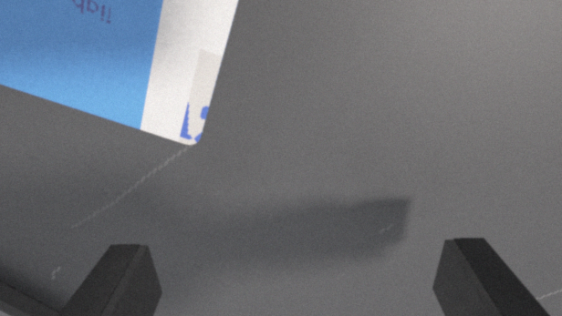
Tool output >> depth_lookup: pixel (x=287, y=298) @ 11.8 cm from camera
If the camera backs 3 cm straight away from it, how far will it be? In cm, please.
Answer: 14.8 cm
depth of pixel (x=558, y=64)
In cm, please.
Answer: Approximately 7.7 cm
